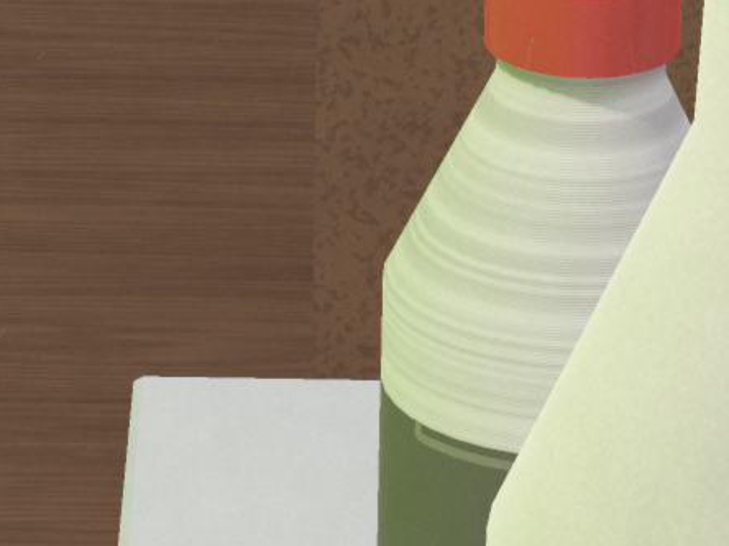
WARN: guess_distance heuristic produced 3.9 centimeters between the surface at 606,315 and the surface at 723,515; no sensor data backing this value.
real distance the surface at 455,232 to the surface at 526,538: 23.2 centimeters
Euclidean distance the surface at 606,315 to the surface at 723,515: 3.1 centimeters
